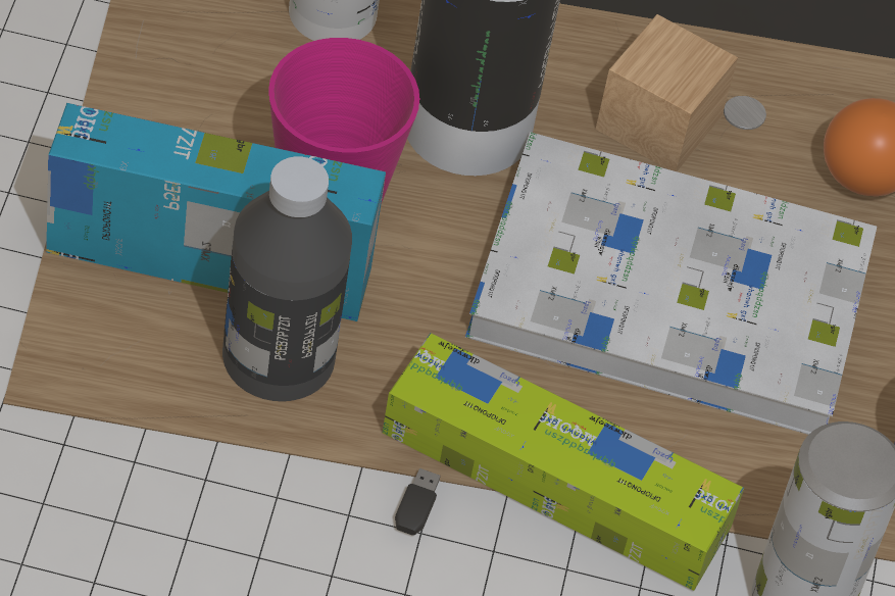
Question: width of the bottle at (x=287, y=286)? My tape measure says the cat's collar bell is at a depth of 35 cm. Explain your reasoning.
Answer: Depth ≈ 167.6 cm
Edge pixels: (230, 272), (345, 284)
Size in pixels = √((345 - 230)² + (284 - 272)²) = 116 px
Focal length ≈ 3180 px
True size = depth · size in pixels / focal length = 167.6 · 116 / 3180 = 6.1 cm
